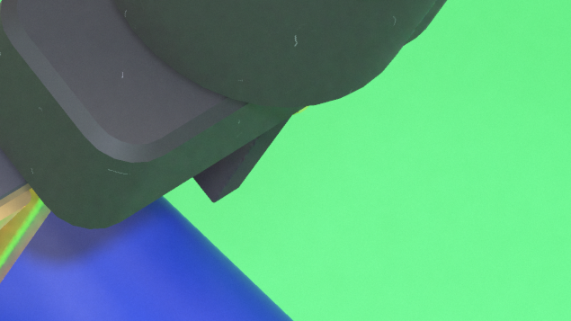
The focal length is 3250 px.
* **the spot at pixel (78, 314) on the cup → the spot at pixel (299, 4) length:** 17 cm.
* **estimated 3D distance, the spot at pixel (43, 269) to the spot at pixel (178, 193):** 94.6 cm.
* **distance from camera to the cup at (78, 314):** 76.9 cm.
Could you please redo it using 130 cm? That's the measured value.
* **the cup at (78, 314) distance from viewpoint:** 130 cm.
